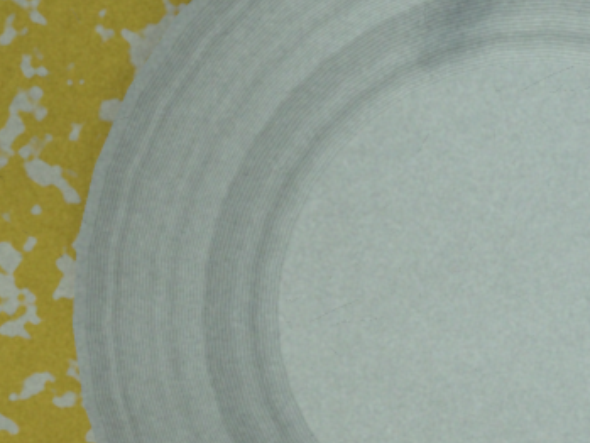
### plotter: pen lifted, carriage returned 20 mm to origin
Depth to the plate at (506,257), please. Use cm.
~21.8 centimeters

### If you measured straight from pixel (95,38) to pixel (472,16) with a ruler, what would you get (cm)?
~9.8 centimeters

